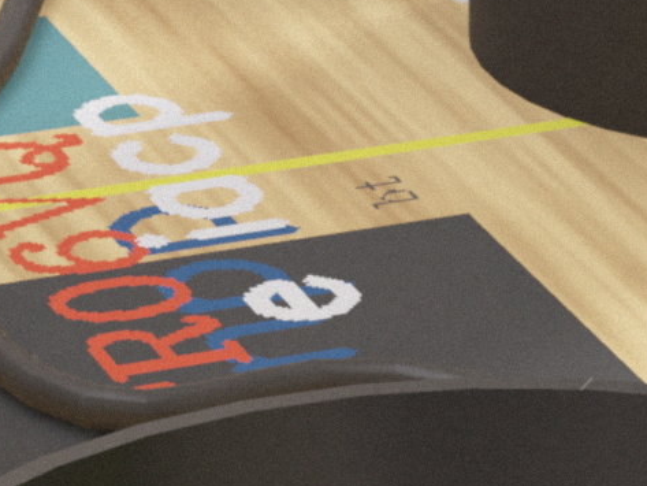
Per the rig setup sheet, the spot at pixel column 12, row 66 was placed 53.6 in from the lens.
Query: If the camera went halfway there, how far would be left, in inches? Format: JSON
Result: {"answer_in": 26.8}
